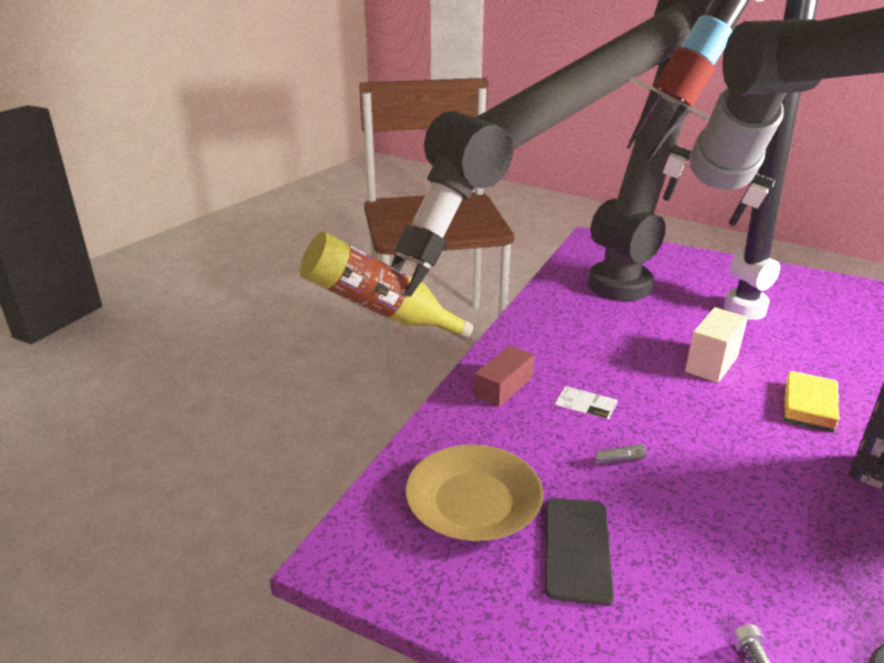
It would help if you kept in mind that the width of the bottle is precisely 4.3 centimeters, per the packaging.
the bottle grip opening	4.3 centimeters
